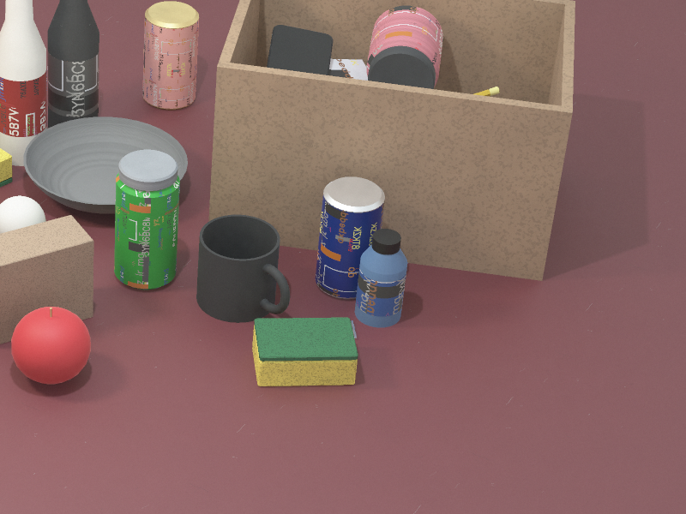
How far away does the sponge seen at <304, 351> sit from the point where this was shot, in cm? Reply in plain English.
Relative to the camera, the sponge seen at <304, 351> sits at a depth of 192 cm.

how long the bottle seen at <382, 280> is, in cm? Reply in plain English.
The span of the bottle seen at <382, 280> along its longest direction is 11 cm.

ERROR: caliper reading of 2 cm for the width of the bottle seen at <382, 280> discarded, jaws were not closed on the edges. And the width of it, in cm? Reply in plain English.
Width-wise, the bottle seen at <382, 280> comes in at 5 cm.

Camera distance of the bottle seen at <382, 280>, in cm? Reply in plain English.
Along the camera's viewing axis, the bottle seen at <382, 280> is 199 cm out.

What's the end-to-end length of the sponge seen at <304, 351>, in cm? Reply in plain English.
The overall length of the sponge seen at <304, 351> works out to 11 cm.

